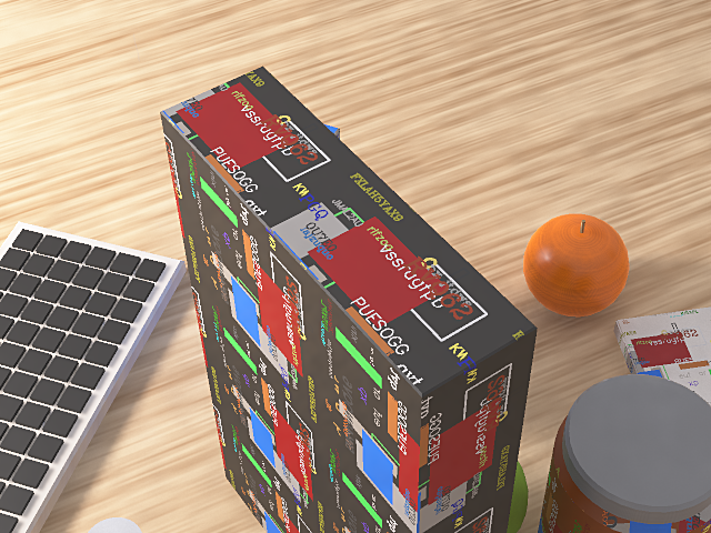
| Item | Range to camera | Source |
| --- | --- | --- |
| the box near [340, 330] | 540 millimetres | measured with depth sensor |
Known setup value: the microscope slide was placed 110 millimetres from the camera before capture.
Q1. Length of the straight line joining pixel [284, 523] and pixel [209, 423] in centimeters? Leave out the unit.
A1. 14.5

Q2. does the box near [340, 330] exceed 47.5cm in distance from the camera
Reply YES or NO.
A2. YES

